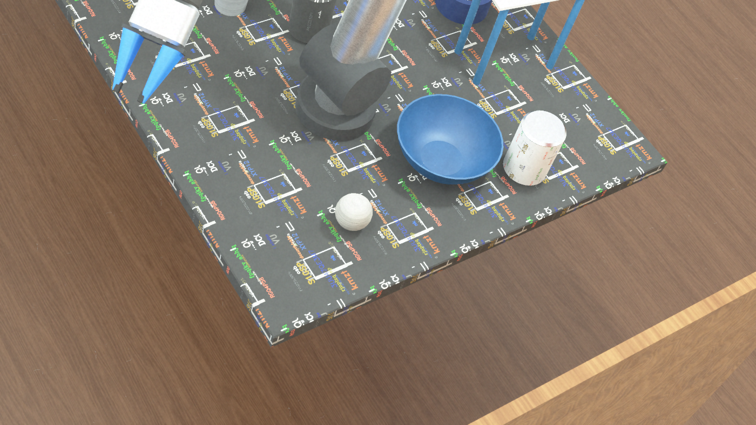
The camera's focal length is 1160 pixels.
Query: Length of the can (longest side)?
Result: 0.13 m
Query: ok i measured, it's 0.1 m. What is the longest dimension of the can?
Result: 0.1 m
